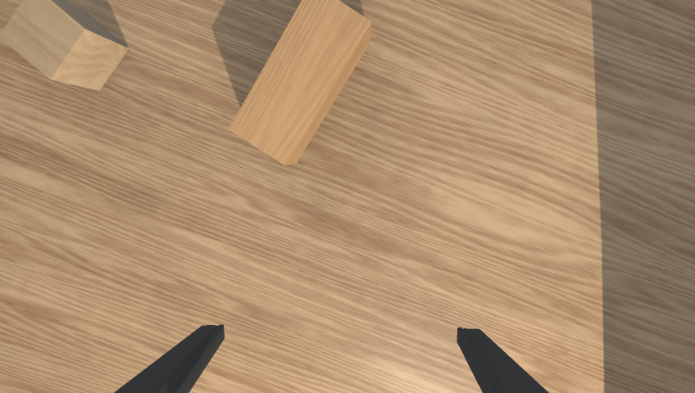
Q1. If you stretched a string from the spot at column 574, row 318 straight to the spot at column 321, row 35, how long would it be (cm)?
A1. 24.3 cm

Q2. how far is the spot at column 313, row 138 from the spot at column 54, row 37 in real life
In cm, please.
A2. 14.8 cm

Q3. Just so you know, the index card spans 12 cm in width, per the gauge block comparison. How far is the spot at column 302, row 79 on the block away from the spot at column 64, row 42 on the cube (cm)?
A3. 13 cm

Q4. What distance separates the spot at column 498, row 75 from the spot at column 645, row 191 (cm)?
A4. 12.1 cm

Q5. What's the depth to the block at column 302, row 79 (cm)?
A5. 17.5 cm

